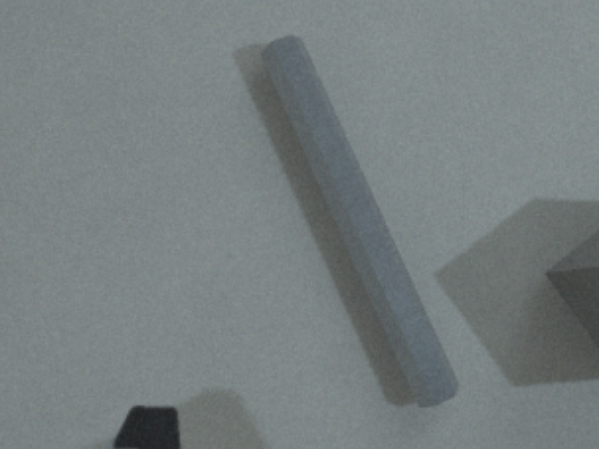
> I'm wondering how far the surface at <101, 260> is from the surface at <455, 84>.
0.088 meters
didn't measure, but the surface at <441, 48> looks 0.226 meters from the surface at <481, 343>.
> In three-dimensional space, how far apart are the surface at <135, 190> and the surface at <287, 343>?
0.046 meters
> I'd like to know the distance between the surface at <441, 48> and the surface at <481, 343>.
0.069 meters
